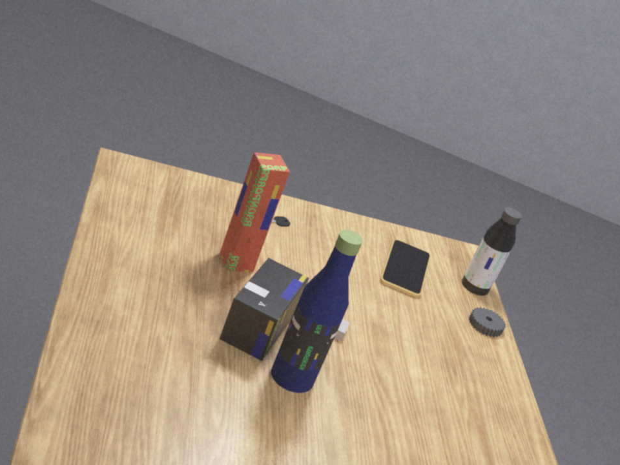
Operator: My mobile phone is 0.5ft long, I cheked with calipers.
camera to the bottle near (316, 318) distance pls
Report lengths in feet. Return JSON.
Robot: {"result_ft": 4}
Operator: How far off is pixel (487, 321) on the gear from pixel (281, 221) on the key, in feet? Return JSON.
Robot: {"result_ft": 1.2}
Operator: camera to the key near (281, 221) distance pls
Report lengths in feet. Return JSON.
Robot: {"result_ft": 5.3}
